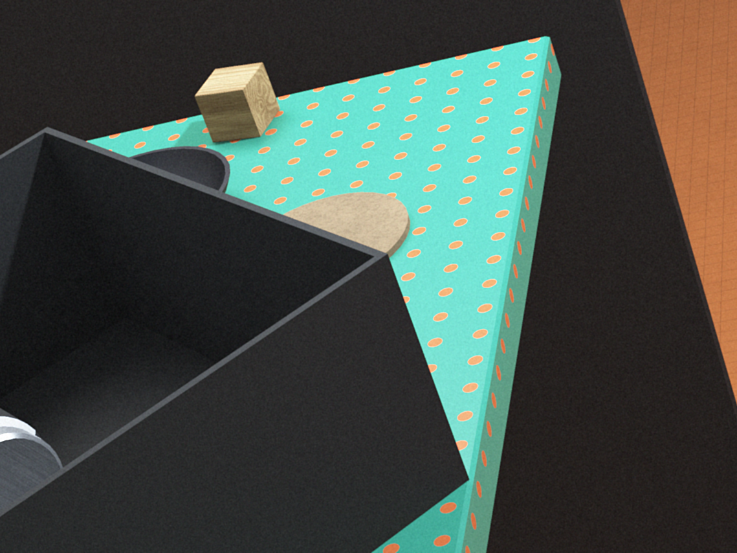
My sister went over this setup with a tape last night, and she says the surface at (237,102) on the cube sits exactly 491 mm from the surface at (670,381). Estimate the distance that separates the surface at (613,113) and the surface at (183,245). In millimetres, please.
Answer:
565 mm
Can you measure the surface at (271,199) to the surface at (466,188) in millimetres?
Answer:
121 mm
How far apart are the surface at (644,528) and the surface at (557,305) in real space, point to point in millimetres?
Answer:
208 mm
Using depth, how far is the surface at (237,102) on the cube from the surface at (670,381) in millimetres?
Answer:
491 mm
